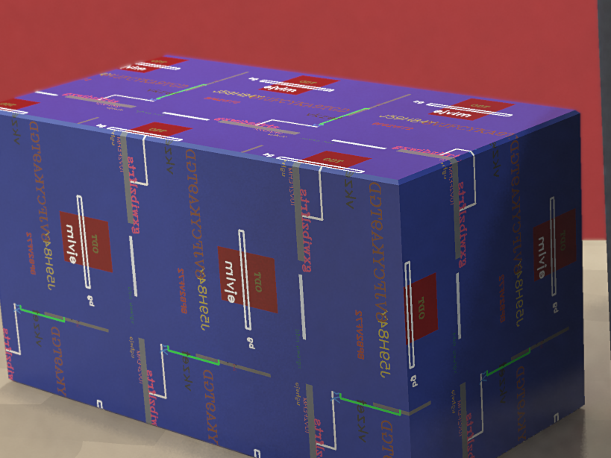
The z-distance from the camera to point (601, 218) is 282 cm.
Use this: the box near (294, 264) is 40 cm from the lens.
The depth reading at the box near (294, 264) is 40 cm.
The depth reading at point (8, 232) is 46 cm.
